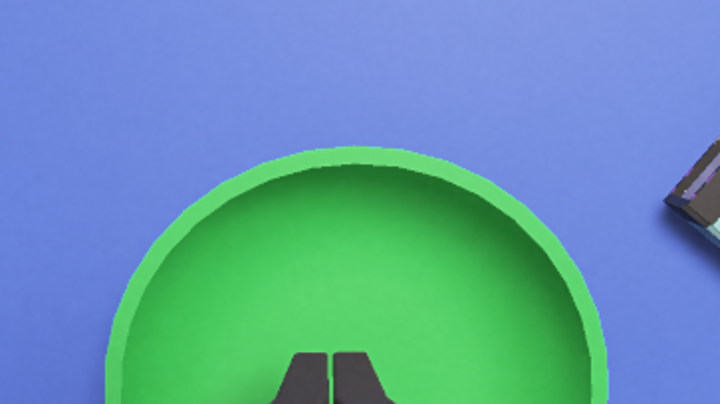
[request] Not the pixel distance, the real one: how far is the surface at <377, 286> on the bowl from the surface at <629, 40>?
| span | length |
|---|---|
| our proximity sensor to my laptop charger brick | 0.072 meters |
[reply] 0.069 meters.
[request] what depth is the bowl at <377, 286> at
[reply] 0.162 meters.
